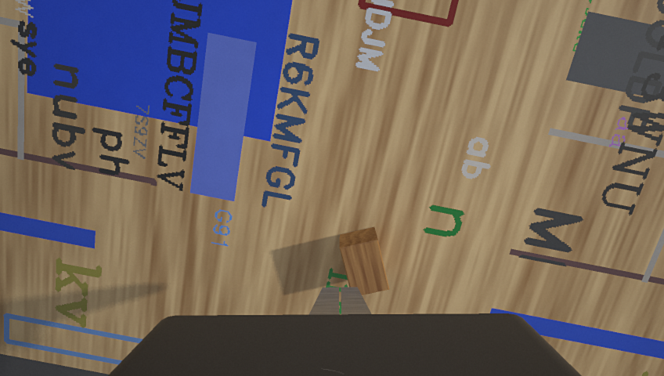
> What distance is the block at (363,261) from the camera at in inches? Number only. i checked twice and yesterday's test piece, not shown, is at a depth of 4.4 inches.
7.3
